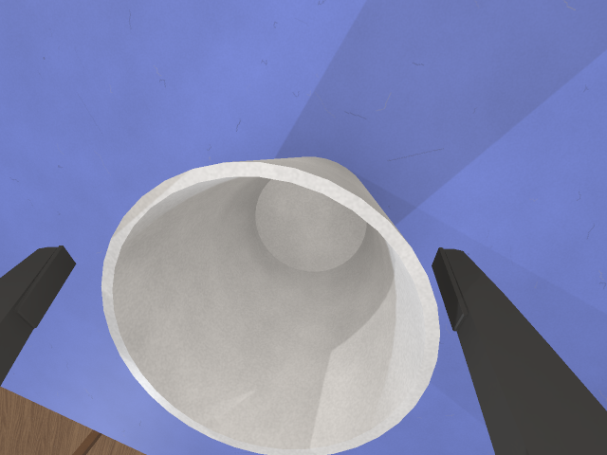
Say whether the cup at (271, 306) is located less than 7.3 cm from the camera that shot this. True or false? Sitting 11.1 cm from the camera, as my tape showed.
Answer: False.
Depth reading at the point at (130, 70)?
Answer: 11.8 cm.
